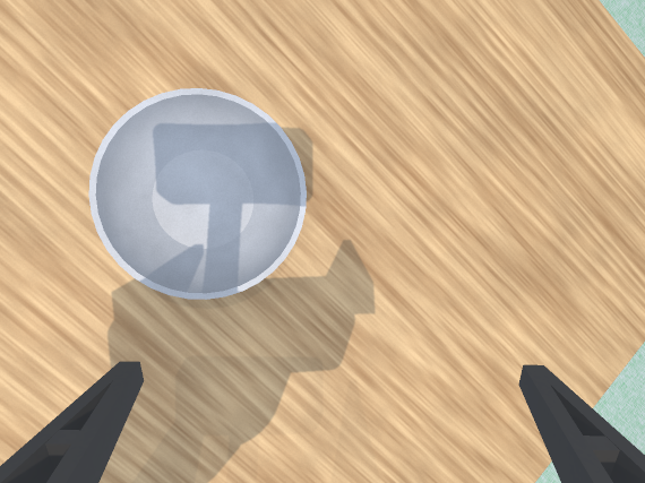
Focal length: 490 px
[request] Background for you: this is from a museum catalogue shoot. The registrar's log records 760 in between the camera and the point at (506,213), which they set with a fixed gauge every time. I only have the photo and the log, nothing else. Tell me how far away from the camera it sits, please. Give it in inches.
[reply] I think there's been a mix-up: it looks like 12.3 in, not 760 in.
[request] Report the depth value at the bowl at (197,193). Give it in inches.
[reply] About 10.5 in
